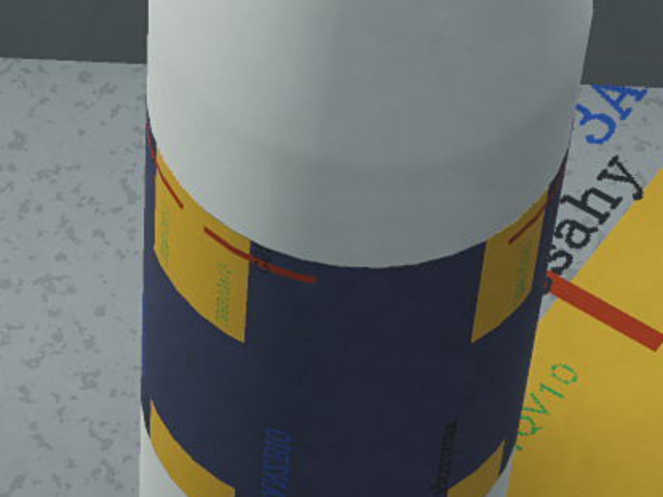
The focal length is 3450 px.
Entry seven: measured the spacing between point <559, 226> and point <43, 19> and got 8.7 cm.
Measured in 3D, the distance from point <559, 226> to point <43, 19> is 8.7 cm.
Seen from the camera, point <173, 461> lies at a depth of 46.1 cm.
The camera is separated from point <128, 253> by 53 cm.
